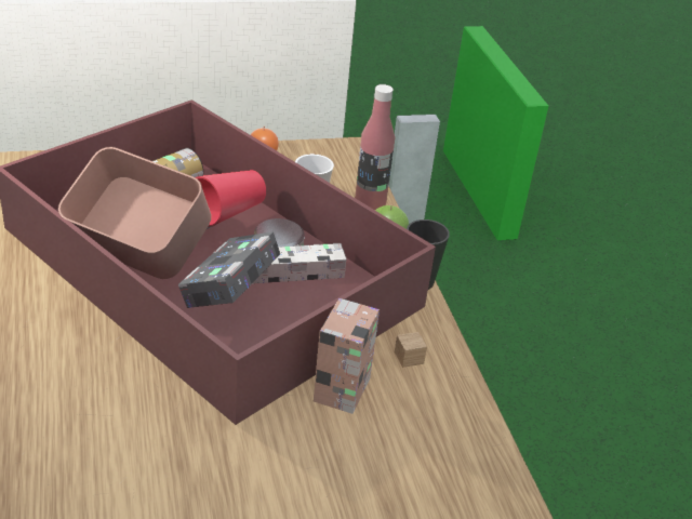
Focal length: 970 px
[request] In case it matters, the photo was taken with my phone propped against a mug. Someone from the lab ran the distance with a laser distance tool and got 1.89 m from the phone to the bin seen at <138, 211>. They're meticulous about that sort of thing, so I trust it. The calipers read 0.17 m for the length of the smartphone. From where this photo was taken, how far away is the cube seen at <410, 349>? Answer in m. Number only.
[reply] 1.73
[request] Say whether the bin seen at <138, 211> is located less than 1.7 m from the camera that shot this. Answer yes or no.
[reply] no
